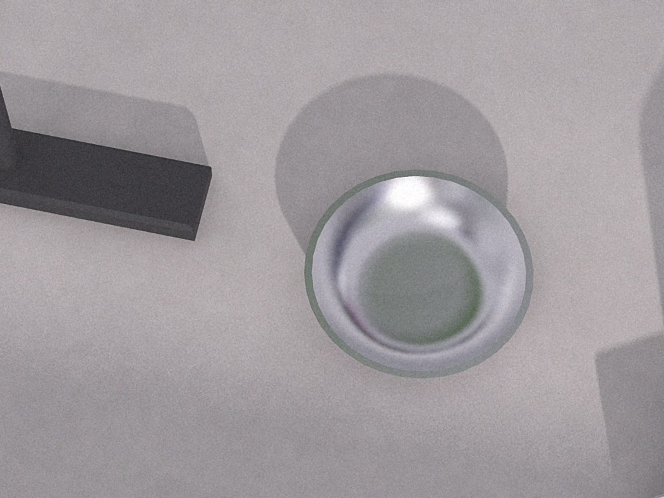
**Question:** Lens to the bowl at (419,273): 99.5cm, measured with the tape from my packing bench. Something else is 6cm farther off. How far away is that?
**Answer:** 105.5cm

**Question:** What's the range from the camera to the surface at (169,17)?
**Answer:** 106.1cm

